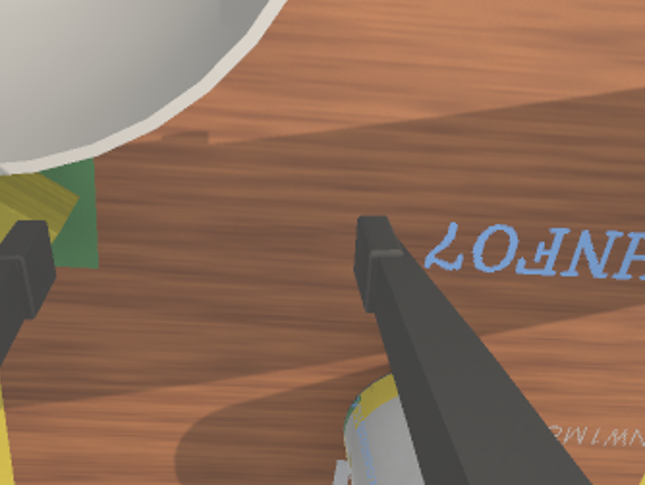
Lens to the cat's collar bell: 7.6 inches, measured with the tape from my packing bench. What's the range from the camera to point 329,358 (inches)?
About 9.5 inches
